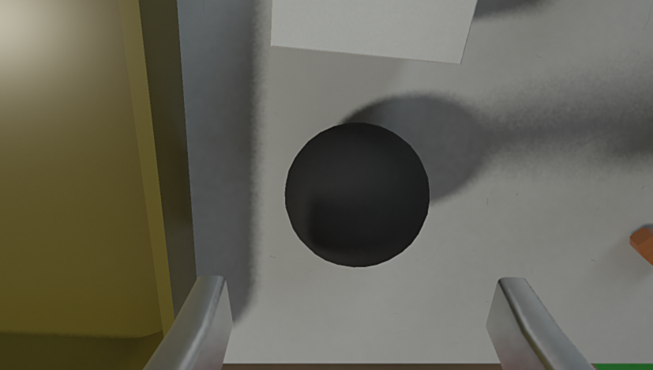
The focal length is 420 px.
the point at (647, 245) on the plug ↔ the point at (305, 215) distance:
17.9 cm
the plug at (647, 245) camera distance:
21.1 cm
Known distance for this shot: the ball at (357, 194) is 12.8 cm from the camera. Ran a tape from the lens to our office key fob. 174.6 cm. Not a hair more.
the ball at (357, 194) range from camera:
12.8 cm
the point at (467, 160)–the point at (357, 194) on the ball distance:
7.1 cm
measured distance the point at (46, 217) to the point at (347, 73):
14.1 cm
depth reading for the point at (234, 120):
16.5 cm
